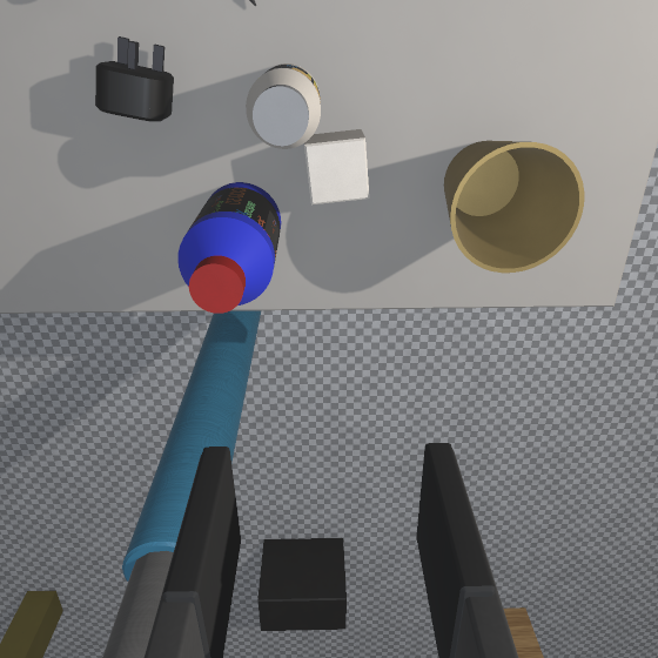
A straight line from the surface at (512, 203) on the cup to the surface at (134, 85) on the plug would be 26.9 cm long.
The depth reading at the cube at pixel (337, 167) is 36.3 cm.
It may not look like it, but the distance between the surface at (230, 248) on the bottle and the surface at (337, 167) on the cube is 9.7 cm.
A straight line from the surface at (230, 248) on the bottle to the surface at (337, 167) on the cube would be 9.7 cm long.
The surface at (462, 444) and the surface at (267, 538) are 69.8 cm apart.
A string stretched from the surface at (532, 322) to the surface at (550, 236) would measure 114.2 cm.
